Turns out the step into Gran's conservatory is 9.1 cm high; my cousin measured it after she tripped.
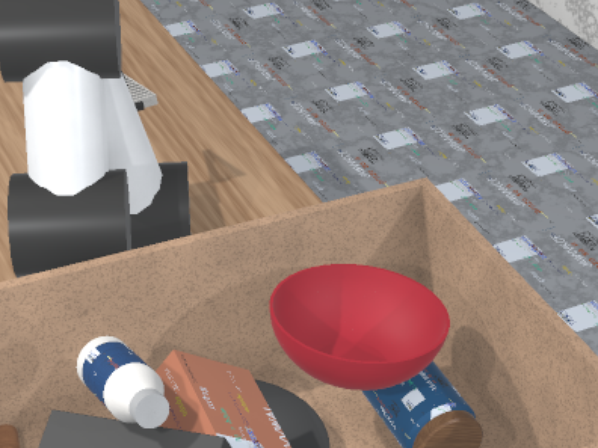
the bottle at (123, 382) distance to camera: 115.9 cm
